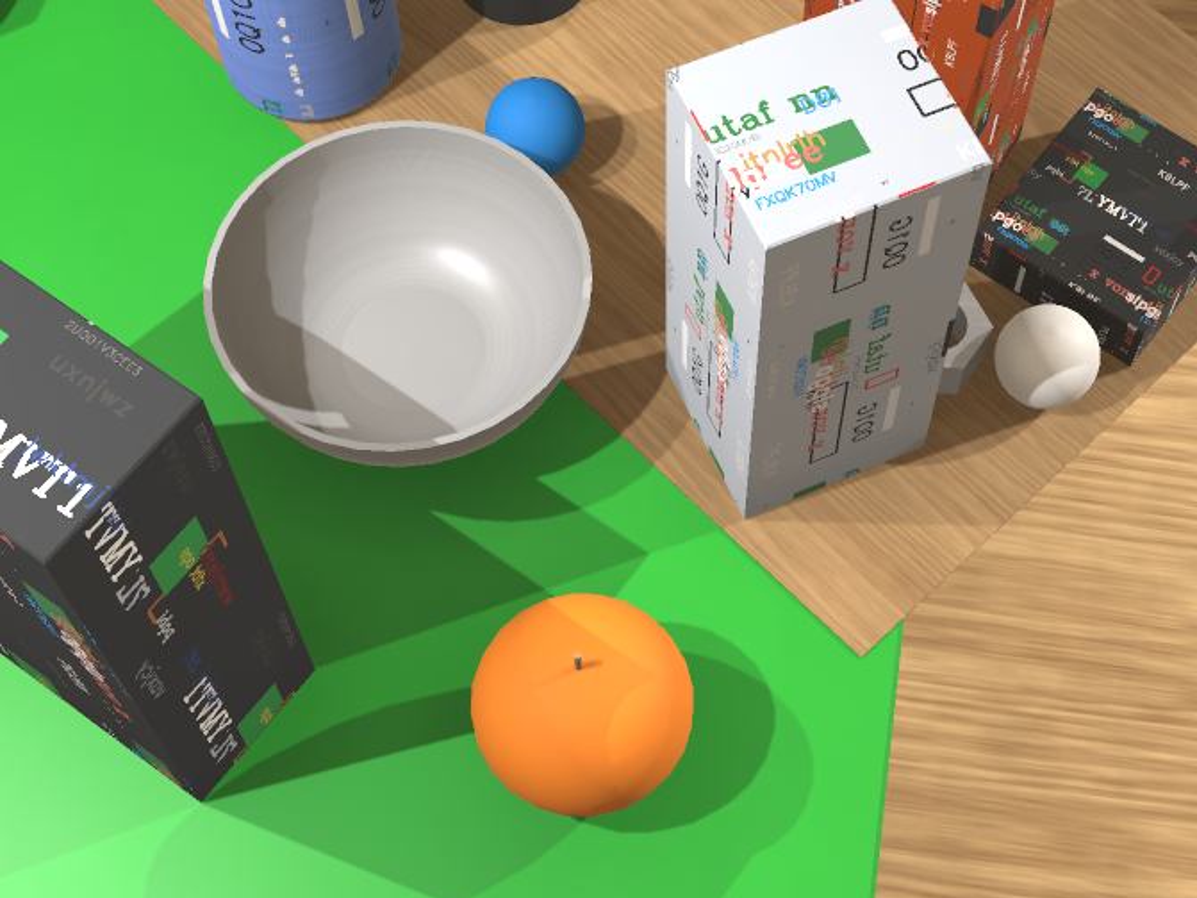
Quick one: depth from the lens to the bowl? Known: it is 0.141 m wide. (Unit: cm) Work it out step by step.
Physical size = 14.1 cm (your figure)
Edges: (204, 281), (588, 304)
Size in the image = sqrt((588 - 204)^2 + (304 - 281)^2) = 385 px
Focal length: about 2080 px
Depth = focal length * physical size / size in the image = 2080 * 14.1 / 385 = 76.2 cm
